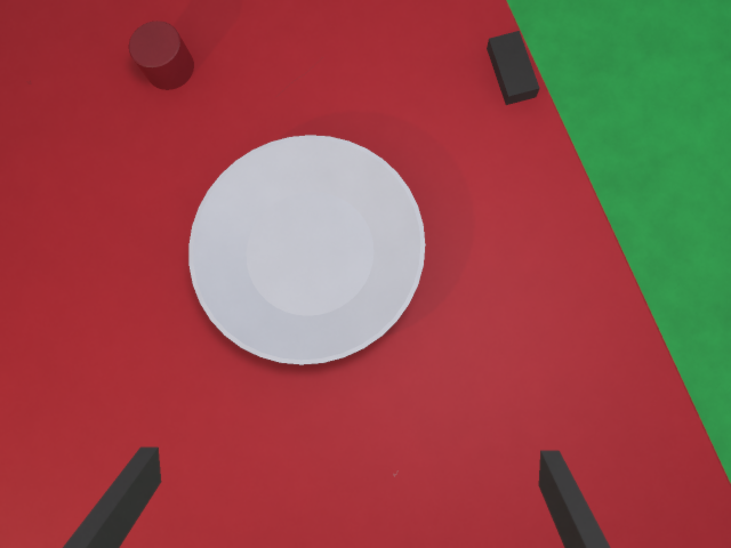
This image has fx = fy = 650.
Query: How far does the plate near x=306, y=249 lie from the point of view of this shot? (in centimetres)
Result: It's 45.6 cm away.
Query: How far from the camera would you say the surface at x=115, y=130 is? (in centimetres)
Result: Roughly 49.1 cm from the viewpoint.
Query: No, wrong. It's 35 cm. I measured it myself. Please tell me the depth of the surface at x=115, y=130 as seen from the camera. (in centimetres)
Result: That's given as 35 cm.
